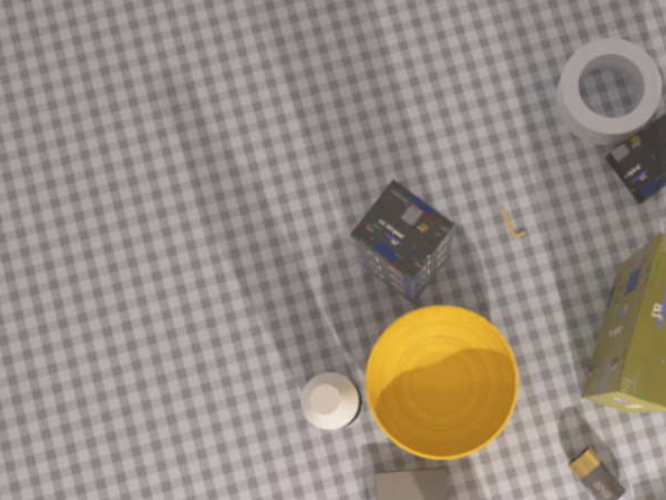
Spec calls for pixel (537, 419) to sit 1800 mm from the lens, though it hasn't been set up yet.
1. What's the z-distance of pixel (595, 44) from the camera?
About 1172 mm.
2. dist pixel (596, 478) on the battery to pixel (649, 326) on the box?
About 235 mm.
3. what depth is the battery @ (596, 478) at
About 1107 mm.
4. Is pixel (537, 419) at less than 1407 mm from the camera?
Yes.
